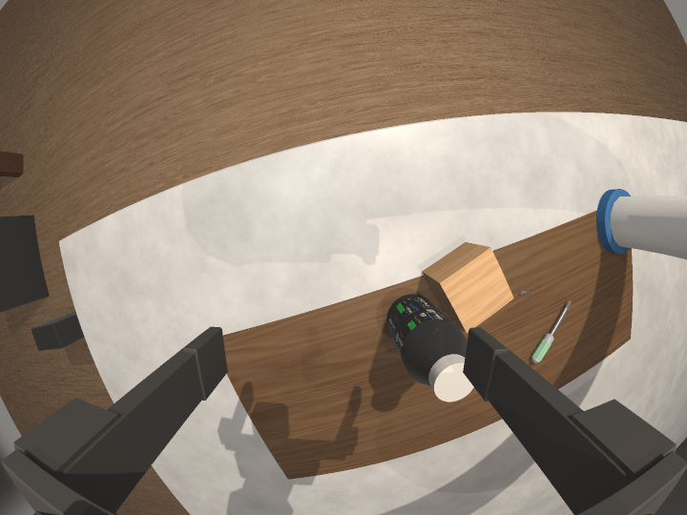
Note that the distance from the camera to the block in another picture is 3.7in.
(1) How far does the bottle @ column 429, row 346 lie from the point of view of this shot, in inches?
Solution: I'd estimate 7.5in.
